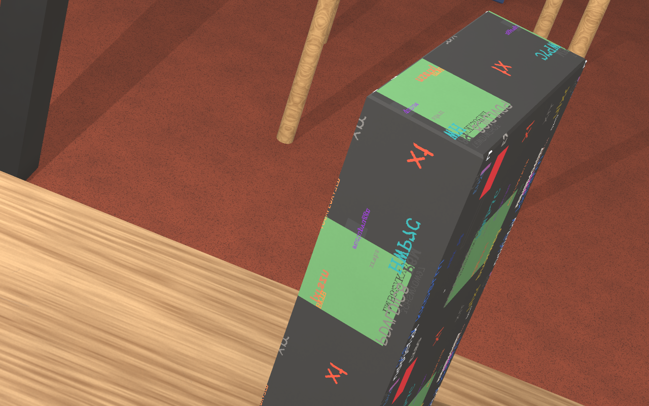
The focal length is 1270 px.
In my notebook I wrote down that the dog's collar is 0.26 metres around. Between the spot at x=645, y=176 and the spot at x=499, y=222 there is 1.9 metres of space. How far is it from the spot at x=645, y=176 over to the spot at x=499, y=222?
1.9 metres

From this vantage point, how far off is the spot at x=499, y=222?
about 0.426 metres

